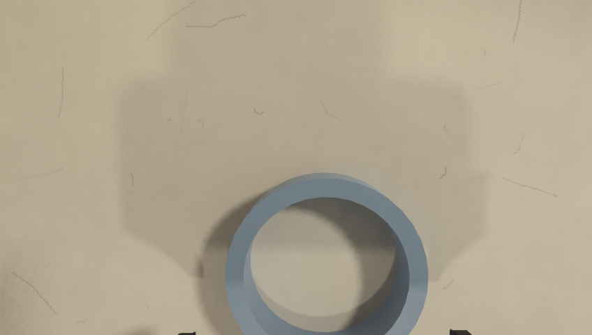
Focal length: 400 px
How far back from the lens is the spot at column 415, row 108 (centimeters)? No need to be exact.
20cm
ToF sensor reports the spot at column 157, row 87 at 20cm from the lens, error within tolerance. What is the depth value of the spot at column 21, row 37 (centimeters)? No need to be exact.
20cm
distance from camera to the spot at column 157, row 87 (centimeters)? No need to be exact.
20cm
